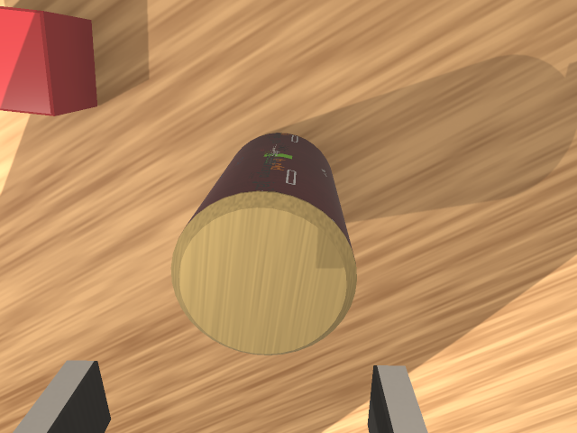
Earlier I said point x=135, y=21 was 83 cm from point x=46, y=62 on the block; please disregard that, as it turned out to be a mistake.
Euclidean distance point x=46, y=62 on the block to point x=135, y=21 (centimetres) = 6
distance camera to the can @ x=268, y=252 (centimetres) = 13
